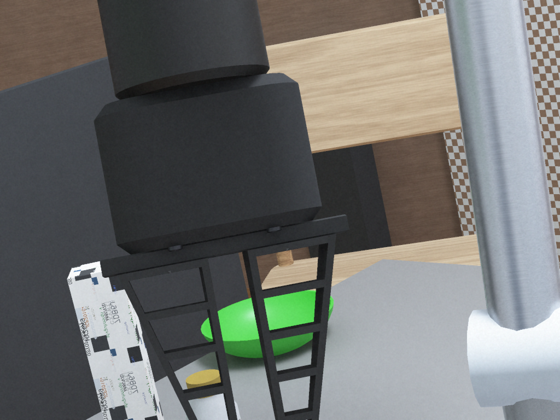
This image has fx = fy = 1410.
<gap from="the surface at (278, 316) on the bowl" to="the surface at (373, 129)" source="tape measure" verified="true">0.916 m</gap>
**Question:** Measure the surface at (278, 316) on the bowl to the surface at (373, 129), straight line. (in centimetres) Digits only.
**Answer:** 91.6

